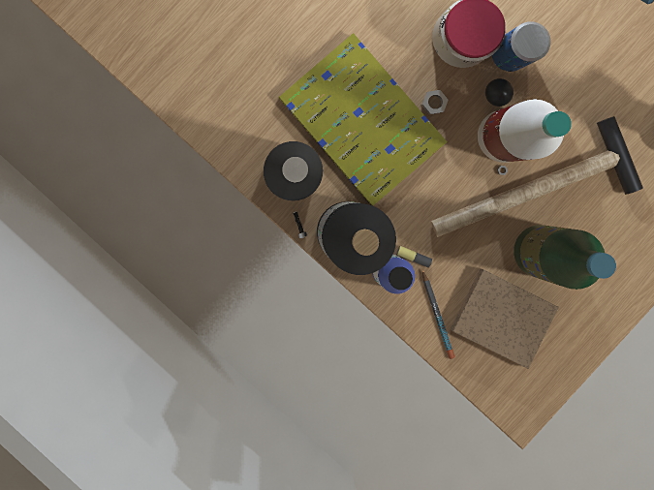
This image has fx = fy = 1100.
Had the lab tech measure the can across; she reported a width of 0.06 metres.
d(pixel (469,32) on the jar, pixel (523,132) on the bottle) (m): 0.23
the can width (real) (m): 0.06
